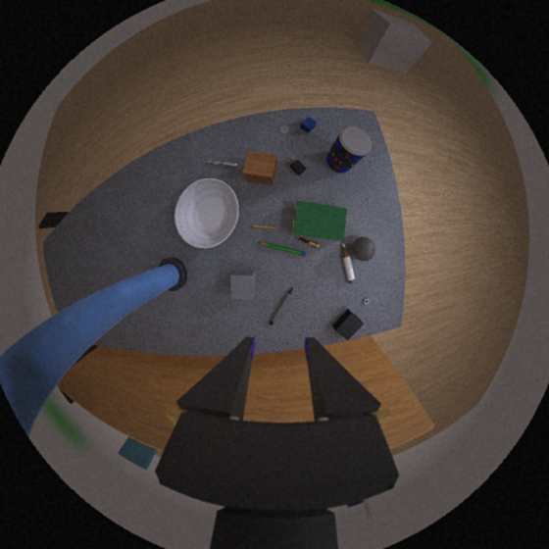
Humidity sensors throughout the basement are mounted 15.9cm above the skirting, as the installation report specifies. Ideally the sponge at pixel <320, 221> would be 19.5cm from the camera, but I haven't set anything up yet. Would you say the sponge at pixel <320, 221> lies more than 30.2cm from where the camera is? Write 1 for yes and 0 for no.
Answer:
1
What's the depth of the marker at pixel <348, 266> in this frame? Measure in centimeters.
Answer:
~40.6cm.
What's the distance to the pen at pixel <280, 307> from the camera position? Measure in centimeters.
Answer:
~44.2cm.
